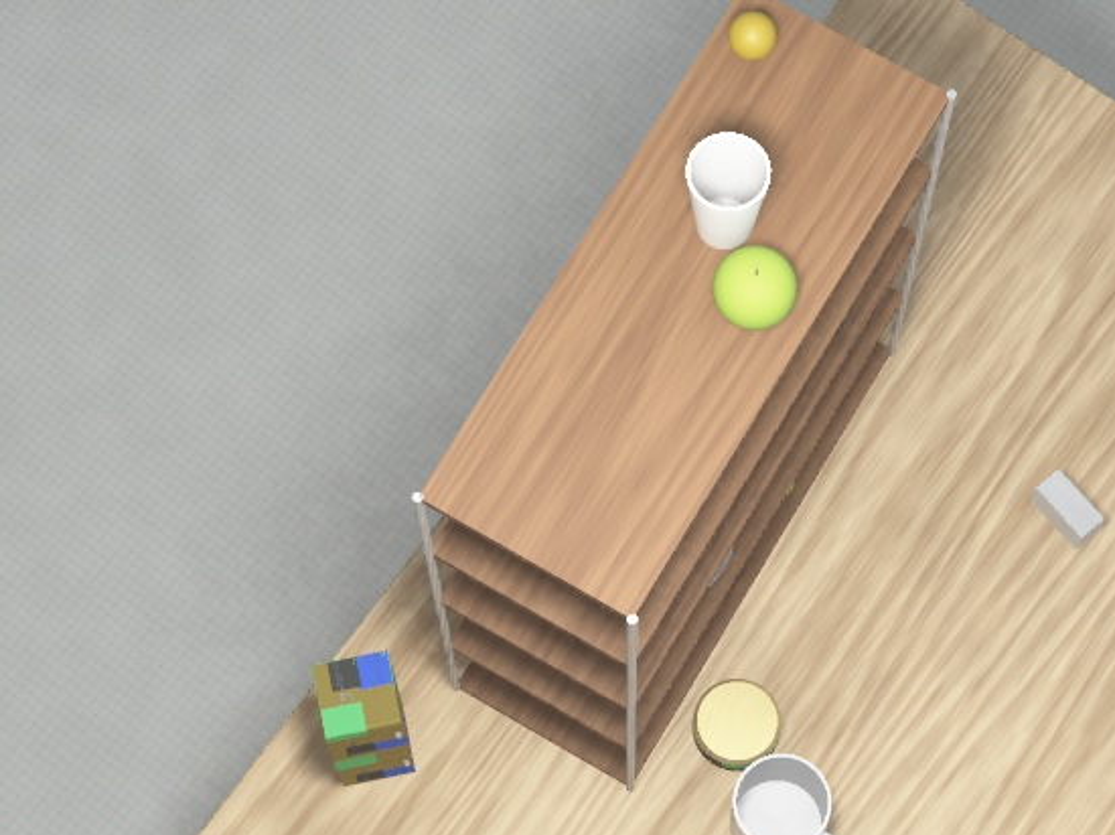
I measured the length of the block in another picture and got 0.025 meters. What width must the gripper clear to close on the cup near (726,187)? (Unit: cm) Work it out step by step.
Distance ≈ 261.8 cm
Opposite edges: (690, 190), (765, 190)
Span in pixels = 765 - 690 = 75 px
Focal length ≈ 3300 px
Real span = distance * span in pixels / focal length = 261.8 * 75 / 3300 = 6.0 cm
